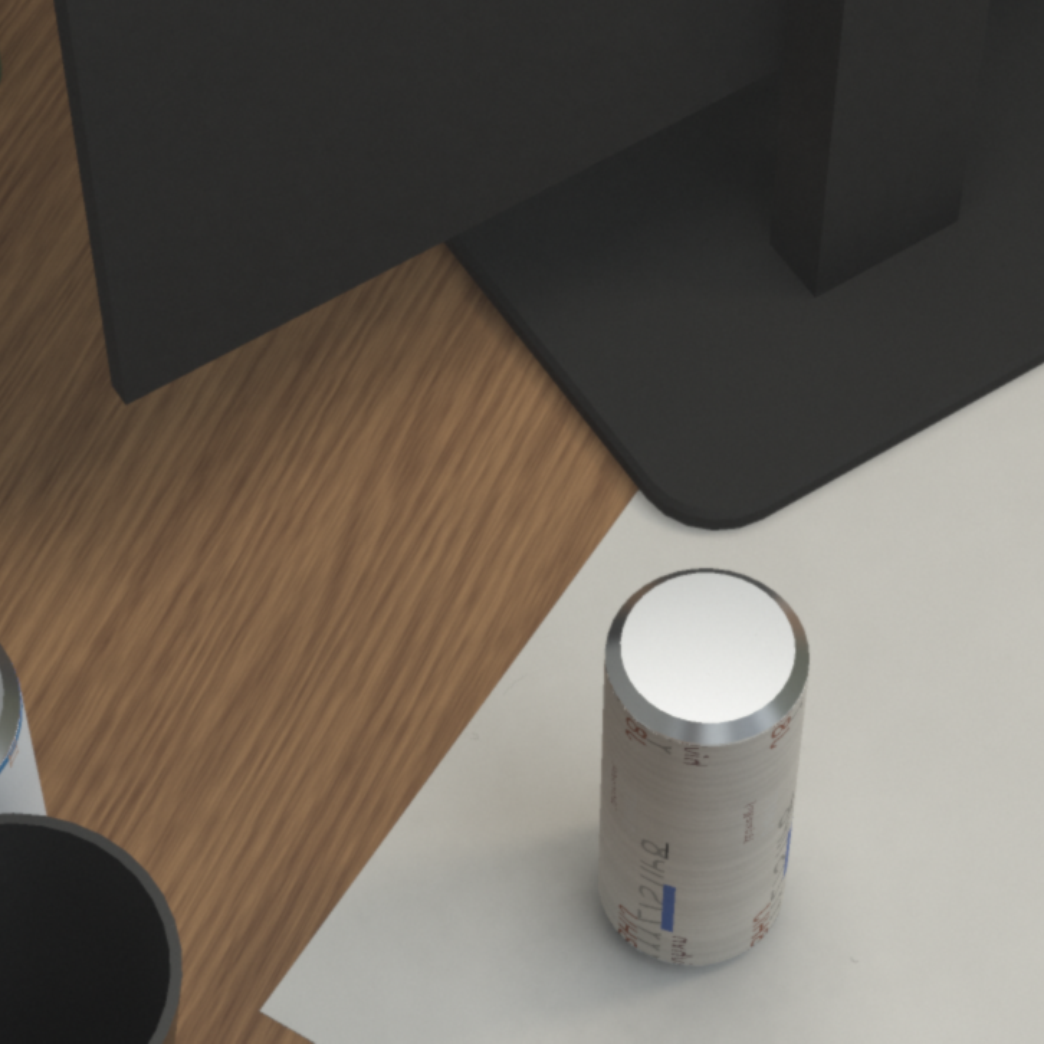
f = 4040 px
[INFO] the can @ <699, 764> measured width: 5.2 cm
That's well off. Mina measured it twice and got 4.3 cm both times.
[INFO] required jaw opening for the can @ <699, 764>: 4.3 cm
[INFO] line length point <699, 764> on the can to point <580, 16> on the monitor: 18 cm
